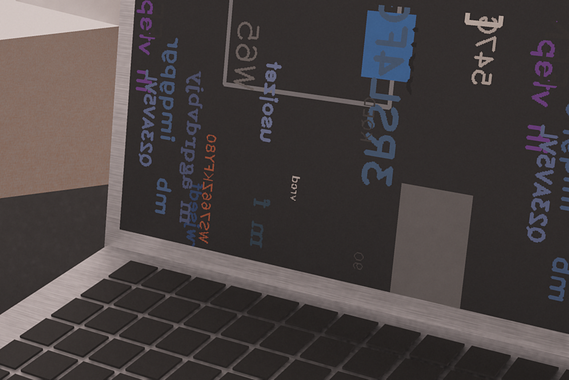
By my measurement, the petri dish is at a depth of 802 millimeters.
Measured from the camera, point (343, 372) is 441 millimeters away.
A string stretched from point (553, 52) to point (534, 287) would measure 89 millimeters.
